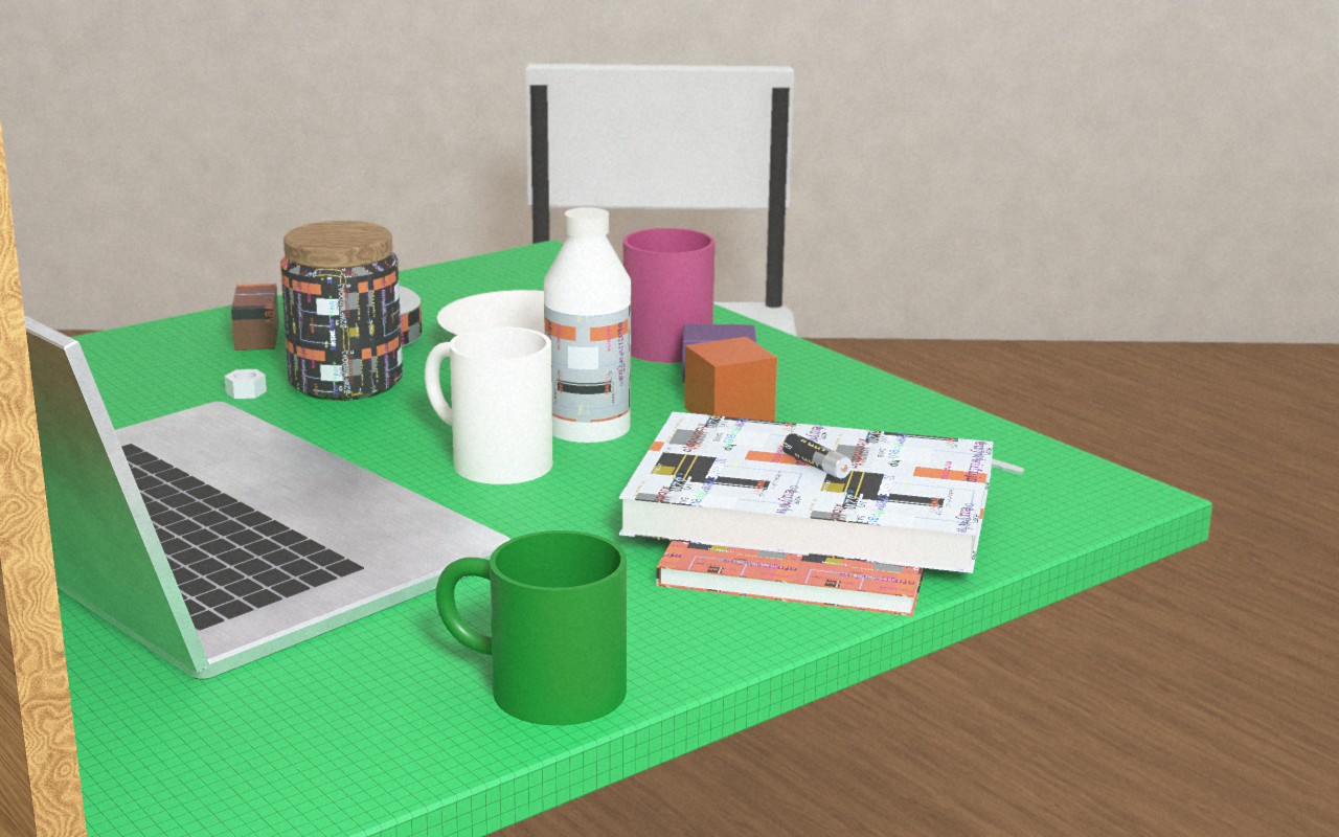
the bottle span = 0.5 ft.
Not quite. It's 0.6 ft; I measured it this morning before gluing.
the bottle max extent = 0.6 ft.
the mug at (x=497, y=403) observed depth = 4.6 ft.
